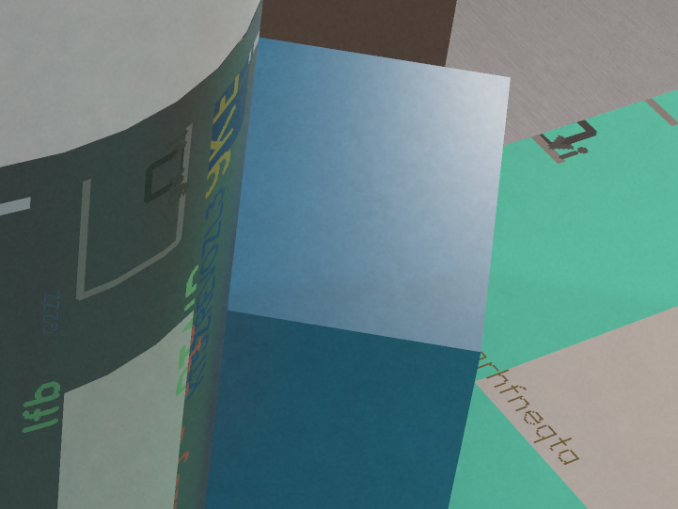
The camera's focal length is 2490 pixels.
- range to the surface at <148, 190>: 23.4 centimetres
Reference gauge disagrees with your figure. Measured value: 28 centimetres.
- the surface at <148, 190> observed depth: 28 centimetres
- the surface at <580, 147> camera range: 57.1 centimetres
